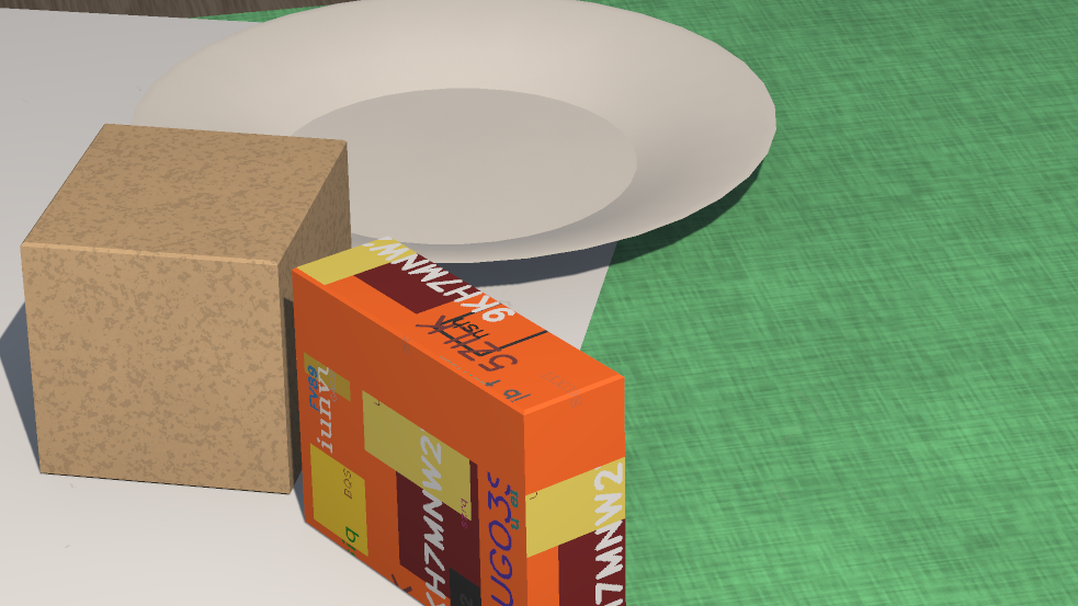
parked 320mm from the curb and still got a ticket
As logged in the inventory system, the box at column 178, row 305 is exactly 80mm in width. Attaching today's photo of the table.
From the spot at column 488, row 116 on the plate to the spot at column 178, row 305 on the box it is 274mm.
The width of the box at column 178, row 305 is 80mm.
